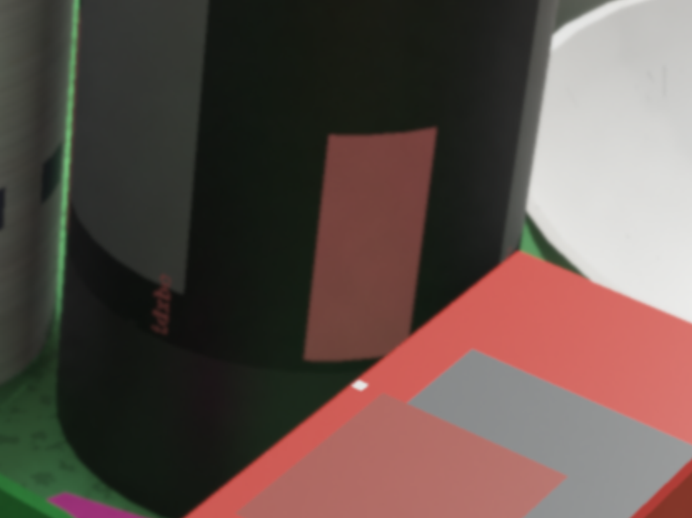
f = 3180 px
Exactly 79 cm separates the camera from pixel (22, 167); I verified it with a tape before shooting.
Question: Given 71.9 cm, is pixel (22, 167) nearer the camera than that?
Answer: No.

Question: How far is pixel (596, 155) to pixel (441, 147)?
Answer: 16.8 cm.

